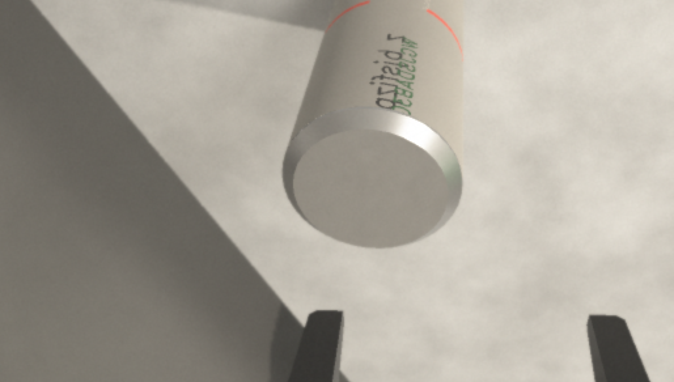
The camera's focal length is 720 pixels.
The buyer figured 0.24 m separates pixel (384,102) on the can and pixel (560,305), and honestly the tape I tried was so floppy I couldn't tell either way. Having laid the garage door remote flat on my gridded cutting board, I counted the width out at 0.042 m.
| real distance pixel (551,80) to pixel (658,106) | 0.05 m |
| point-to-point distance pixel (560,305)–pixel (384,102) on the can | 0.27 m |
